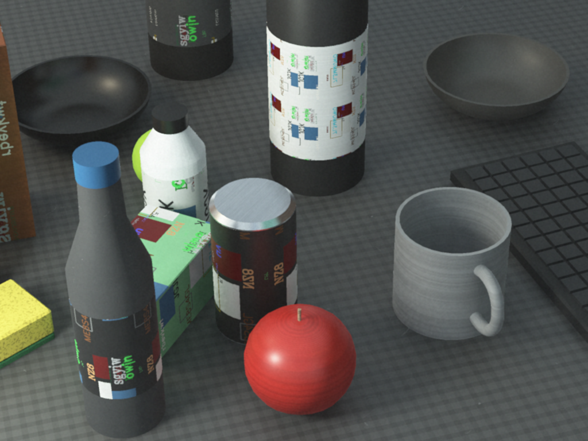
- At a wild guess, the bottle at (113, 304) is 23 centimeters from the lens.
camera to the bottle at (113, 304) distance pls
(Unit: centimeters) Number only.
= 92.7
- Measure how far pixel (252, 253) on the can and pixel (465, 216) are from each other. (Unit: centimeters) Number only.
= 19.9
